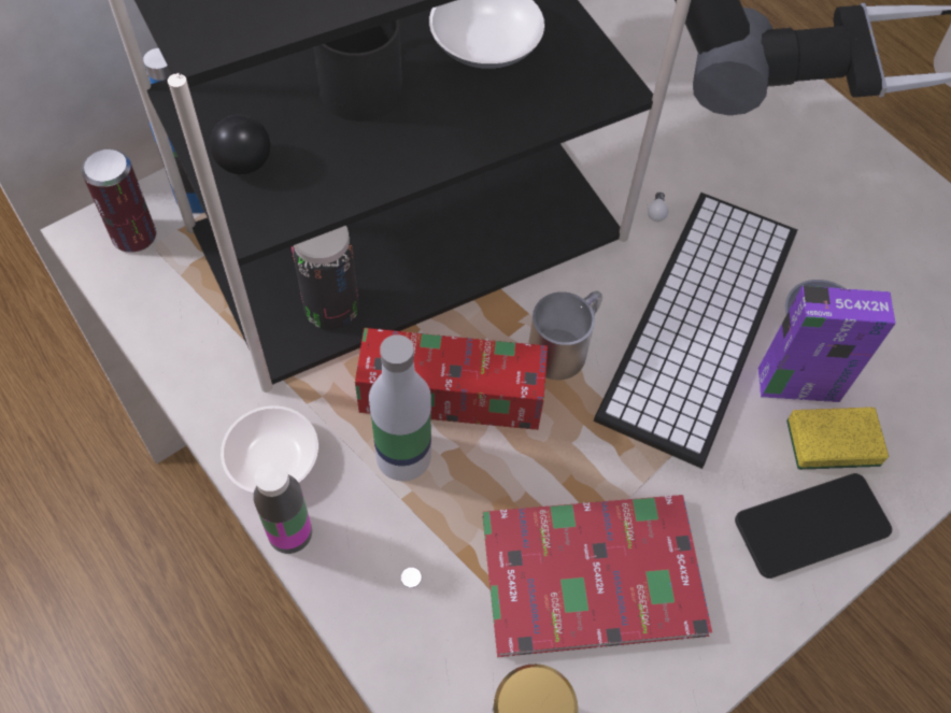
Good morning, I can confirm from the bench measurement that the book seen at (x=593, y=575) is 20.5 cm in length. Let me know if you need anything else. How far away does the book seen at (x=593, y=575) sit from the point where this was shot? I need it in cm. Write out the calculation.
Physical size ≈ 20.5 cm (given)
Endpoints: (490, 584), (697, 563)
Size in pixels = √((697 - 490)² + (584 - 563)²) = 208 px
Focal length ≈ 1050 px
Depth = focal length · physical size / size in pixels = 1050 · 20.5 / 208 = 103.5 cm
